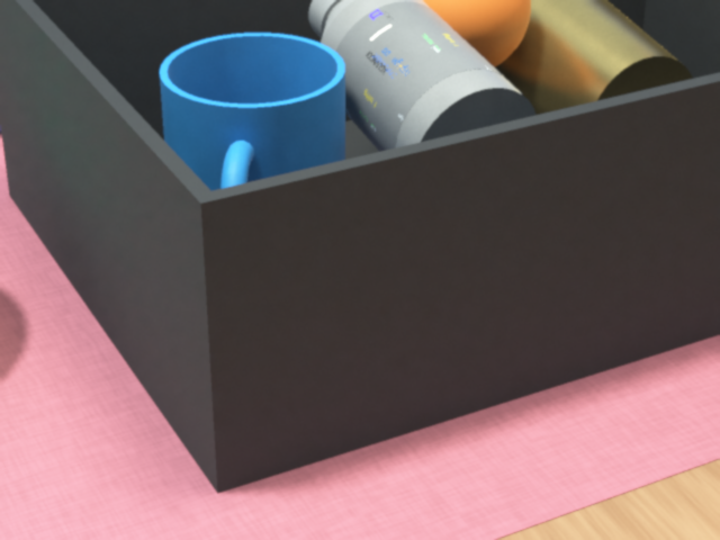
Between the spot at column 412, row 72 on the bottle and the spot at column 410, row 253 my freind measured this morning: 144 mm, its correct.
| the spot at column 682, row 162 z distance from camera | 797 mm |
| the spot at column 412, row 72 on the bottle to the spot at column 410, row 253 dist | 144 mm |
